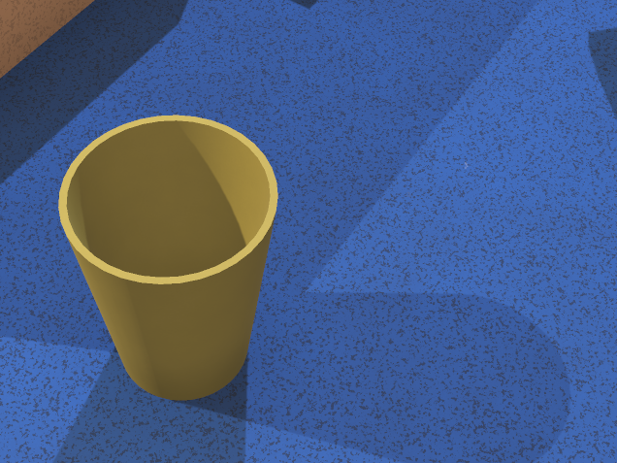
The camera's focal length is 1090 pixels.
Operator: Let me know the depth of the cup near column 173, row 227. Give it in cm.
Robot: 48
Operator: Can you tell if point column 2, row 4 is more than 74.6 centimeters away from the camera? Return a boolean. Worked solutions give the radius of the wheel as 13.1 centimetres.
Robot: False
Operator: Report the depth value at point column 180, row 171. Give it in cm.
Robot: 45.6
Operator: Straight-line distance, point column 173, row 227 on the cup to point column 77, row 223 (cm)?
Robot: 6.5
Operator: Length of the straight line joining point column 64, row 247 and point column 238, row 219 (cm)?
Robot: 11.2
